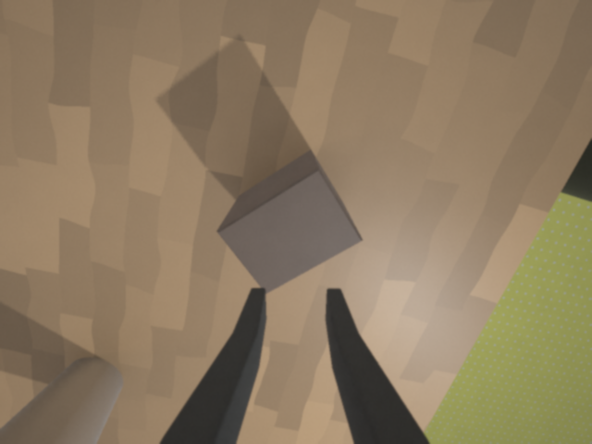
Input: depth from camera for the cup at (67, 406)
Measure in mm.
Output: 238 mm
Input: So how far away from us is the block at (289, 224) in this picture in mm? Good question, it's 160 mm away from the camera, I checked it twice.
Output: 160 mm
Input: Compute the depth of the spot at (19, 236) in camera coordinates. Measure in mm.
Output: 241 mm
